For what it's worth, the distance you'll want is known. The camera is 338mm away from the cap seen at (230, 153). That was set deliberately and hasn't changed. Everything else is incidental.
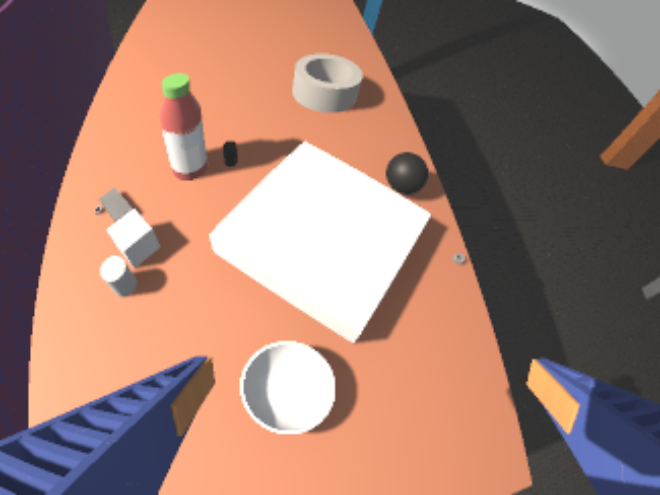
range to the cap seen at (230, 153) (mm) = 338
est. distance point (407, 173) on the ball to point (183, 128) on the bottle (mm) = 203
